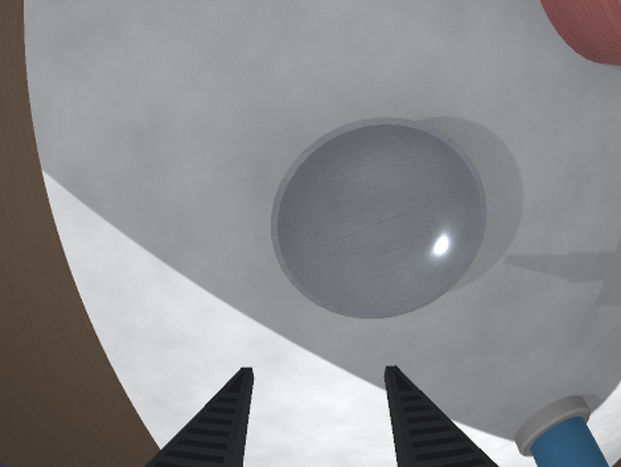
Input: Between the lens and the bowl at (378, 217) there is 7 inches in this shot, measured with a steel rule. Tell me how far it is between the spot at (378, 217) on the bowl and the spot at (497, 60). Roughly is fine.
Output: 4 inches.
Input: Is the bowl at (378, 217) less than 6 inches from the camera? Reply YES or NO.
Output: NO.
